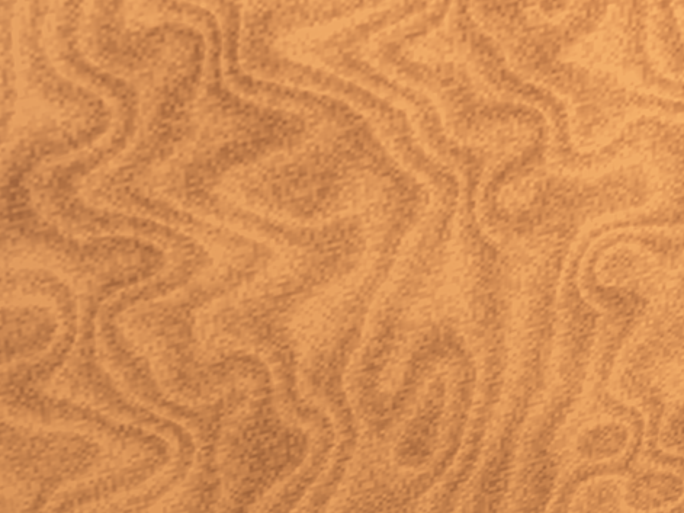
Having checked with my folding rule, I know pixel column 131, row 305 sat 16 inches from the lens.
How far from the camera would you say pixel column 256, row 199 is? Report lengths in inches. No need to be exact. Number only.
16

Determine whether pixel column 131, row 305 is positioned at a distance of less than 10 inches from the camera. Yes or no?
no

